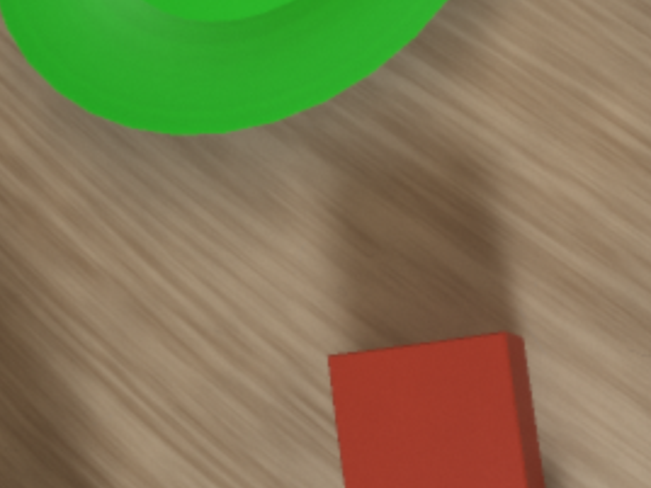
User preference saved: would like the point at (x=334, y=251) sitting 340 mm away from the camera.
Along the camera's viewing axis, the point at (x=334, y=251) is 304 mm out.
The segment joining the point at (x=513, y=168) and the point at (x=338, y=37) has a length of 65 mm.
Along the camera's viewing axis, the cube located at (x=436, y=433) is 244 mm out.
